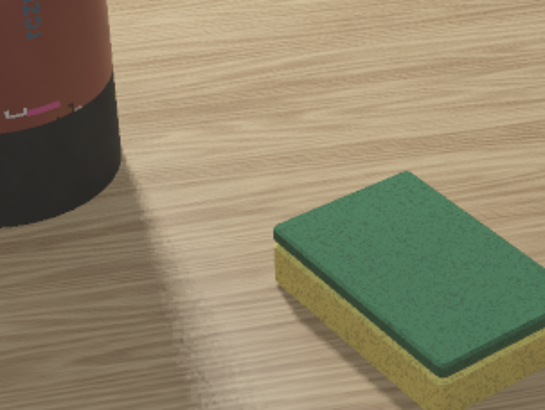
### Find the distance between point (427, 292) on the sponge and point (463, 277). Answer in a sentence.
The direct distance between point (427, 292) on the sponge and point (463, 277) works out to 1.4 cm.

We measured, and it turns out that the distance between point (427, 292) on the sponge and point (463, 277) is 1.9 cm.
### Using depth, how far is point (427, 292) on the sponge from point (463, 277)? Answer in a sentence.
The distance from point (427, 292) on the sponge to point (463, 277) is 1.9 cm.

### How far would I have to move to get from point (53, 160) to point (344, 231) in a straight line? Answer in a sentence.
Going straight from point (53, 160) to point (344, 231) covers 15.2 cm.

